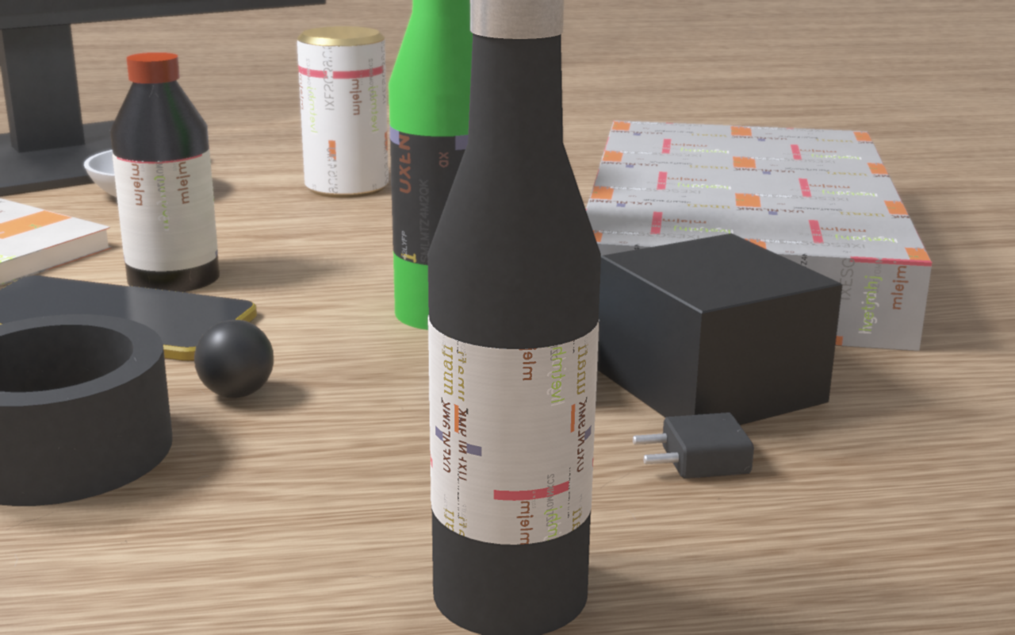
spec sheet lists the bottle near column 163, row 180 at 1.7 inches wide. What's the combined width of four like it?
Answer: 6.8 inches.
